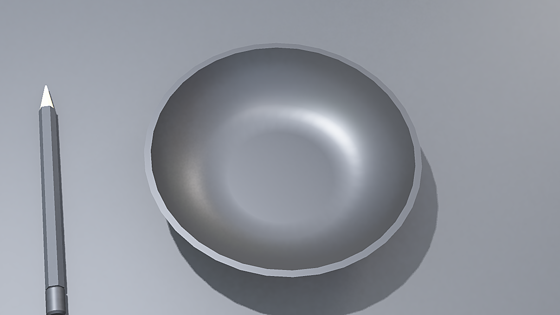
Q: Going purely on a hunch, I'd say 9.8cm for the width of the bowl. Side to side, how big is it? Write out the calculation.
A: Distance ≈ 36.1 cm
Edges: (147, 133), (419, 186)
Span in pixels = √((419 − 147)² + (186 − 133)²) = 277 px
Focal length ≈ 800 px
Real span = distance × span in pixels / focal length = 36.1 × 277 / 800 = 12.5 cm
